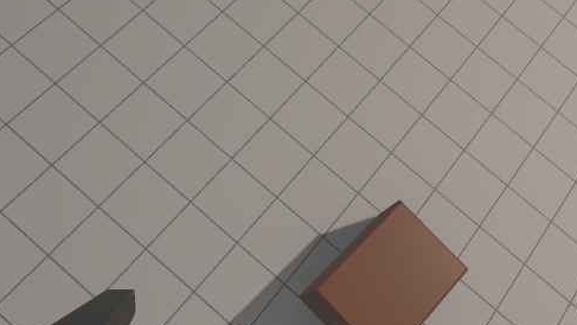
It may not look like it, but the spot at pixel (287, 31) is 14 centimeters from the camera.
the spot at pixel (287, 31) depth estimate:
14 centimeters
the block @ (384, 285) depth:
11 centimeters
